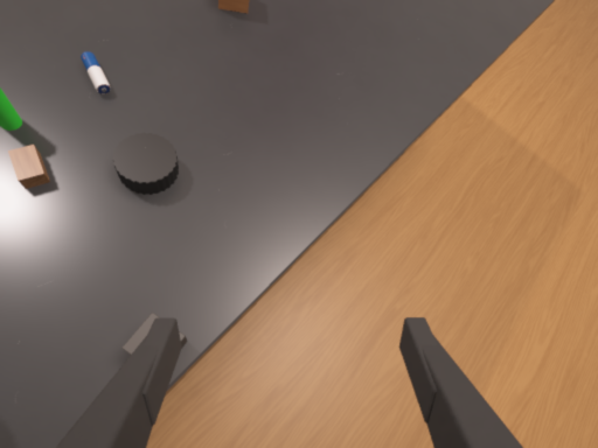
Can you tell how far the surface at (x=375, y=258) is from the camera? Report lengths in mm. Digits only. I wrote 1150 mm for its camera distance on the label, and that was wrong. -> 1107
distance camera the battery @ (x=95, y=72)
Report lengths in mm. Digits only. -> 387
